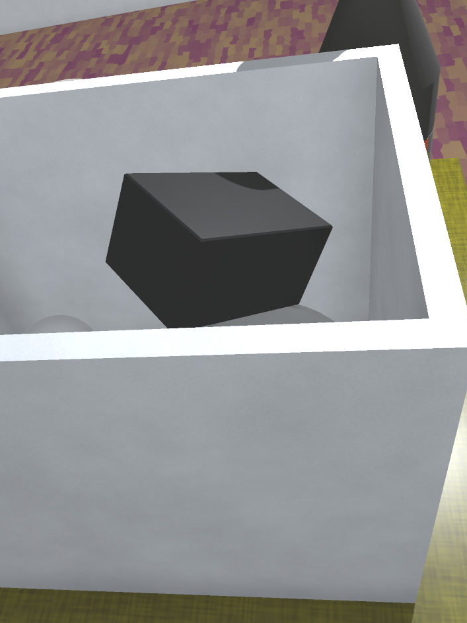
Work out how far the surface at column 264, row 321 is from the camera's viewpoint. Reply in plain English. About 32.7 centimeters.
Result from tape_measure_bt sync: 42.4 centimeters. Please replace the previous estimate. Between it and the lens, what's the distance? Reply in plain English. That's 42.4 centimeters.
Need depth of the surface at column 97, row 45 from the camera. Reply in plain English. The depth is 411.1 centimeters.
